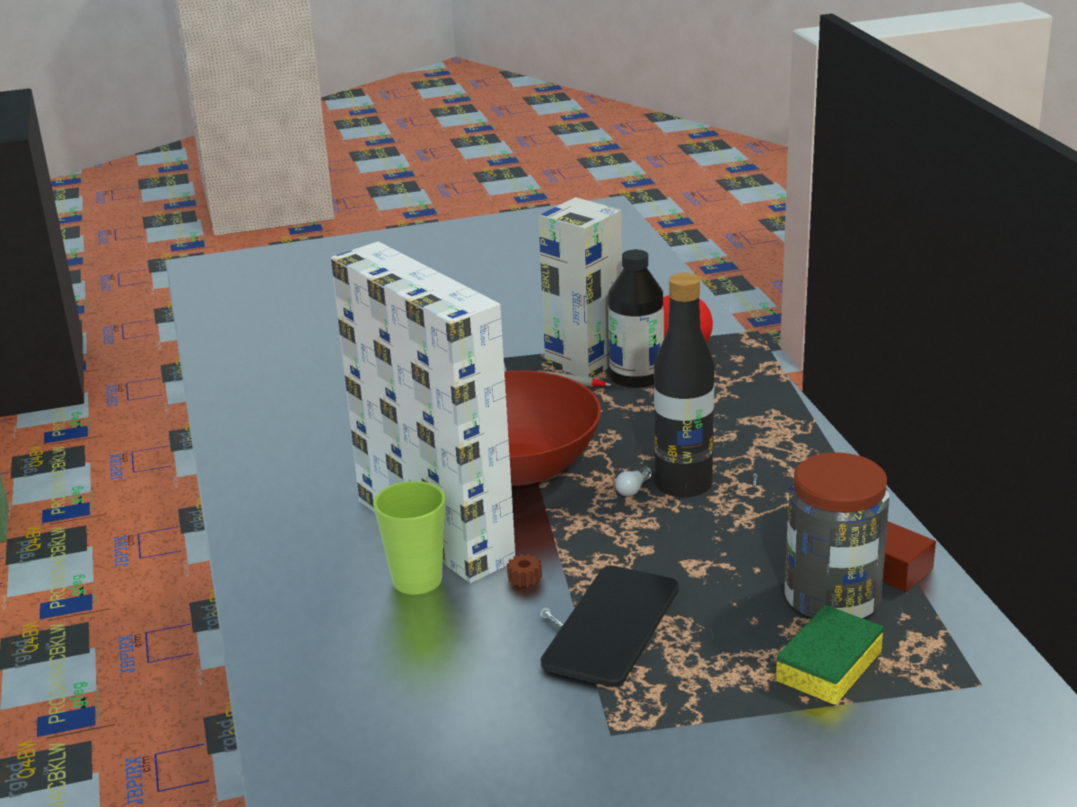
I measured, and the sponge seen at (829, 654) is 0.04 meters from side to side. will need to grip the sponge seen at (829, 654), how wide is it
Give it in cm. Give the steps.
True size ≈ 4.0 cm (as stated)
No estimate is needed, so the answer is 4.0 cm.
